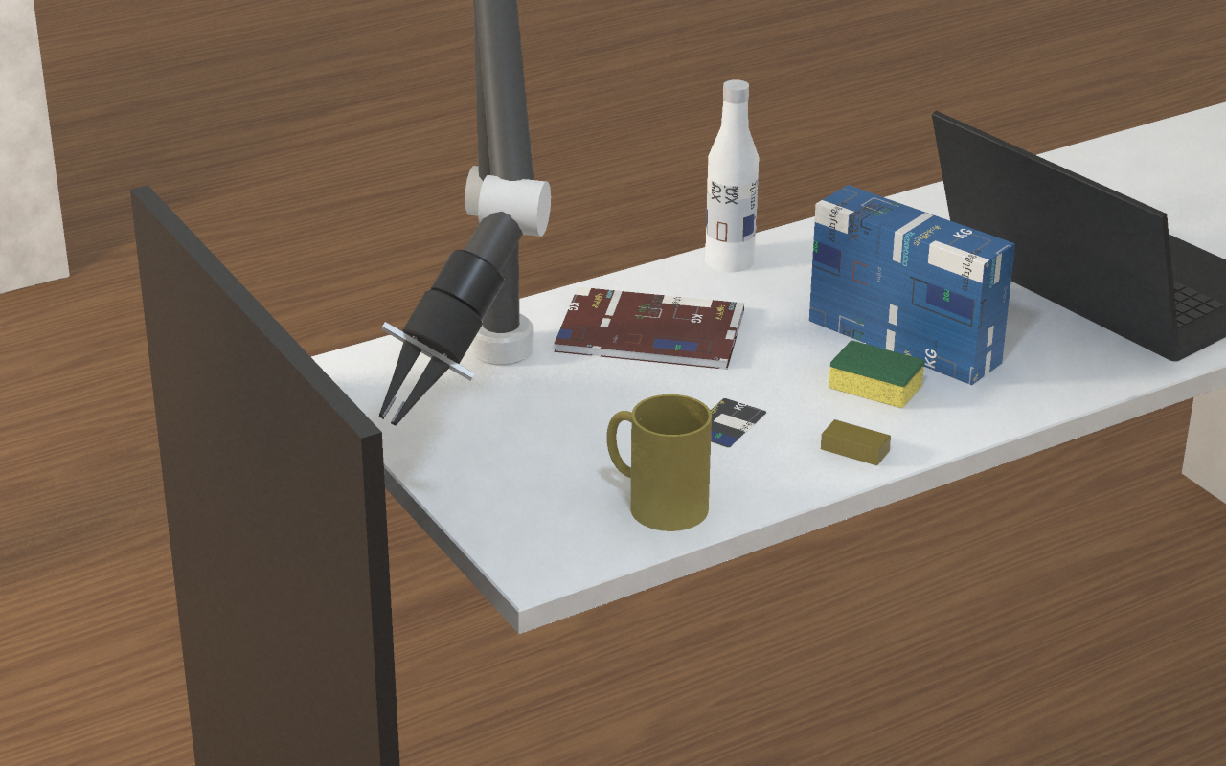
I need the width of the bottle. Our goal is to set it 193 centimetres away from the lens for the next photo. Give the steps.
Distance ≈ 271.9 cm
Opposite edges: (708, 175), (758, 176)
Apparent size = √((758 - 708)² + (176 - 175)²) = 50 px
Focal length ≈ 2310 px
Physical size = distance × apparent size / focal length = 271.9 × 50 / 2310 = 5.9 cm
